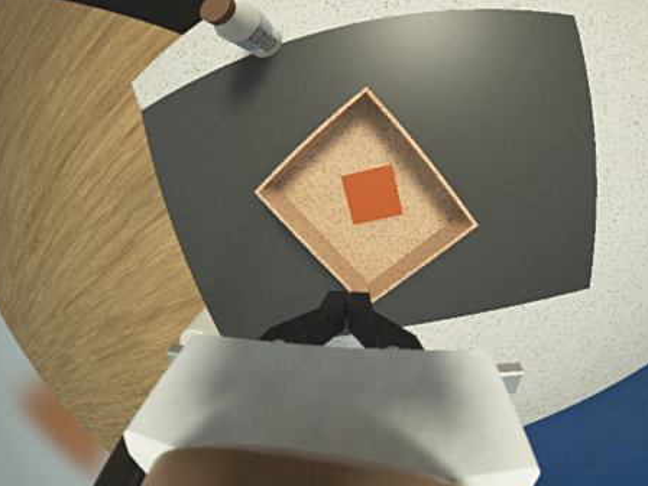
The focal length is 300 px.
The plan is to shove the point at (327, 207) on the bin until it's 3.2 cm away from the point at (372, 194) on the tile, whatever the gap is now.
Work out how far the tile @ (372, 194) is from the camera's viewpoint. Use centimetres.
35.5 centimetres.
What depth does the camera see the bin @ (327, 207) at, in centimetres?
37.7 centimetres.
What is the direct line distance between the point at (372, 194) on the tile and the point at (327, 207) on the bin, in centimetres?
5.8 centimetres.
